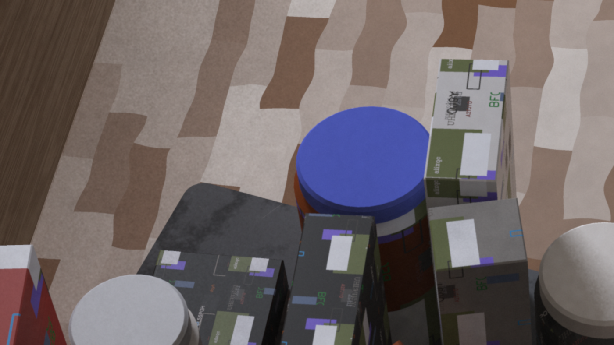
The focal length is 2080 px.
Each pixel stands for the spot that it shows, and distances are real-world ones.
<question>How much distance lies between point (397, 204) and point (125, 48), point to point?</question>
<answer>359 mm</answer>
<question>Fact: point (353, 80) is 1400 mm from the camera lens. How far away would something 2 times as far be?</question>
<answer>2800 mm</answer>
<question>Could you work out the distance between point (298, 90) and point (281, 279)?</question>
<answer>178 mm</answer>
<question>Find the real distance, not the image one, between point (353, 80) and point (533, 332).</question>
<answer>243 mm</answer>
